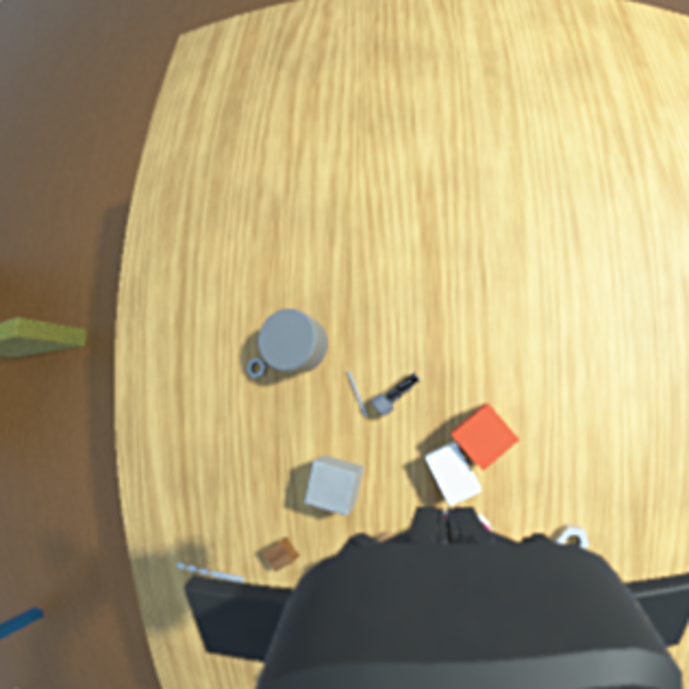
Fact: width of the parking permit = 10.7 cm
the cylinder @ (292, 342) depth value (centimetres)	34.4
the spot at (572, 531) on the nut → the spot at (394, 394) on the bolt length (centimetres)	19.1
